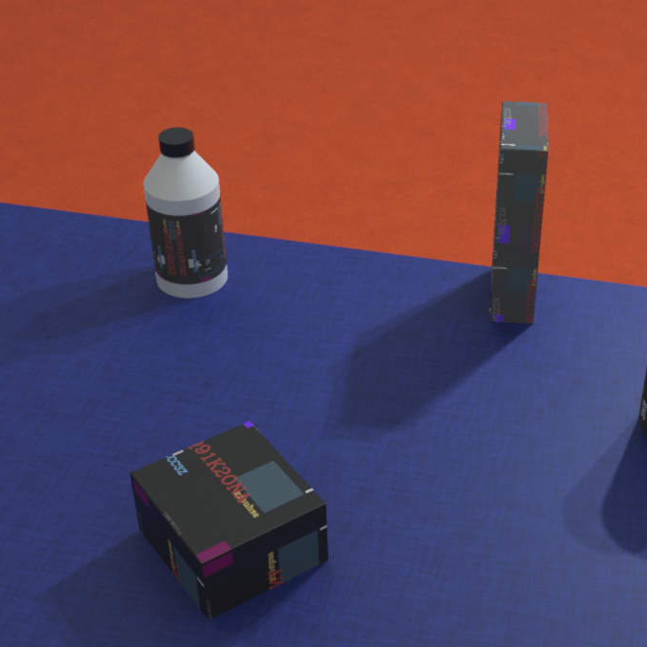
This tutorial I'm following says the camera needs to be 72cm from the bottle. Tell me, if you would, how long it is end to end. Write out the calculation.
Depth ≈ 115.2 cm
Endpoints: (175, 128), (193, 297)
Span in pixels = √((193 − 175)² + (297 − 128)²) = 170 px
Focal length ≈ 1300 px
True span = depth × span in pixels ÷ focal length = 115.2 × 170 ÷ 1300 = 15.1 cm
